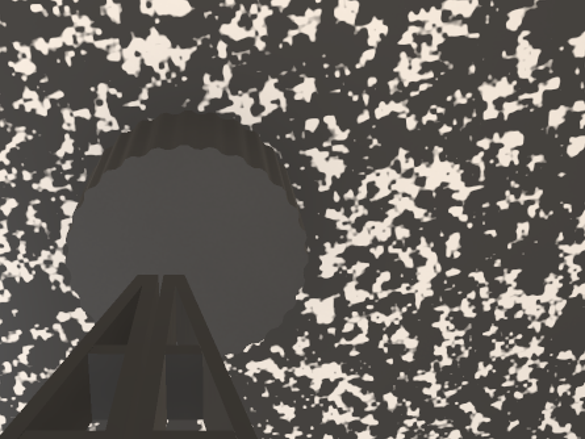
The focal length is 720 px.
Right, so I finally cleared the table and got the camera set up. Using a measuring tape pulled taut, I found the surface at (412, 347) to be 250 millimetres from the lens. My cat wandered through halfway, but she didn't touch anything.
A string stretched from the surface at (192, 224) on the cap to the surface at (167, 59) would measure 50 millimetres.
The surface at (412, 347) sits 250 millimetres from the camera.
